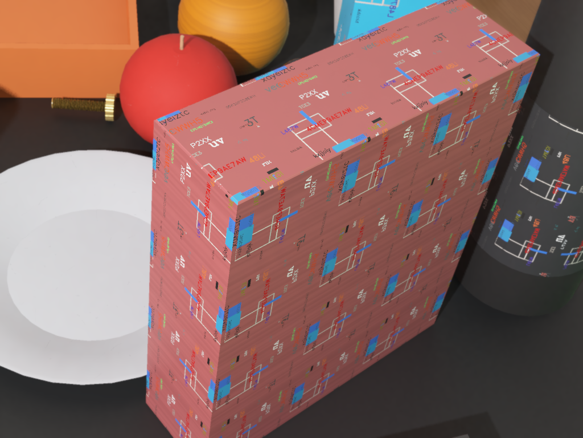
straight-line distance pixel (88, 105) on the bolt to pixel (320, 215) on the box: 32.6 centimetres
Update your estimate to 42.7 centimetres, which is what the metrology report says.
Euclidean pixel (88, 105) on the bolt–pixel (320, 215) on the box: 42.7 centimetres
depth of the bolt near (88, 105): 88.9 centimetres
